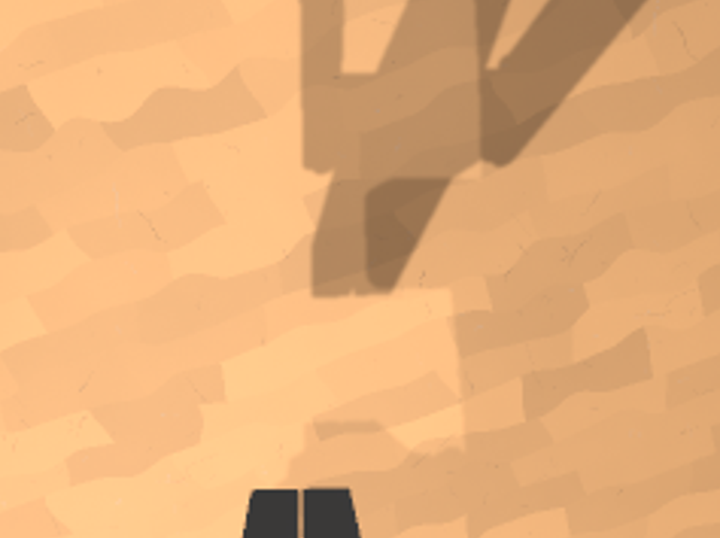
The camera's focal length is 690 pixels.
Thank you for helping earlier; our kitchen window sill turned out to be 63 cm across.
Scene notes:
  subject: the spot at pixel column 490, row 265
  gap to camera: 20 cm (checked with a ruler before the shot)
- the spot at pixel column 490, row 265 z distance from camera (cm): 20
